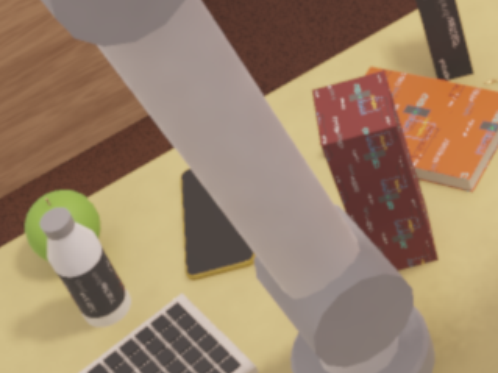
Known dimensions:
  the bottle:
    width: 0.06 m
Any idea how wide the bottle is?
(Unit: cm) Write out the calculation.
Actual span = 6.0 cm (from the question)
So the width is 6.0 cm.
